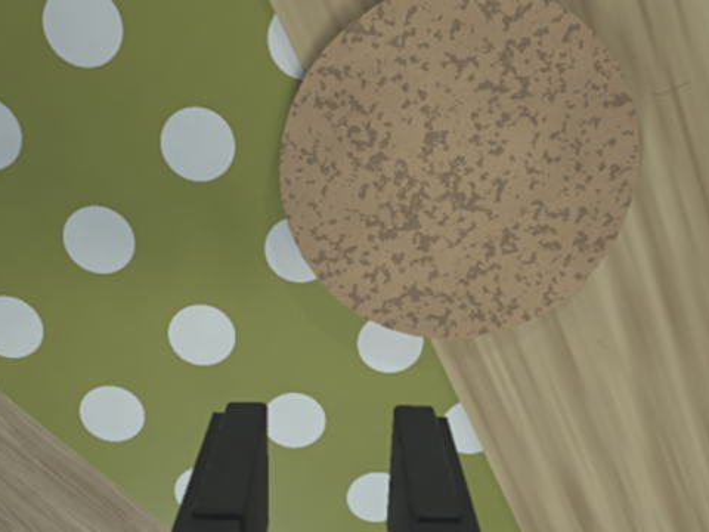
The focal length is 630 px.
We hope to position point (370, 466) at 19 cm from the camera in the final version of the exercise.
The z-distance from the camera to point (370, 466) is 21 cm.
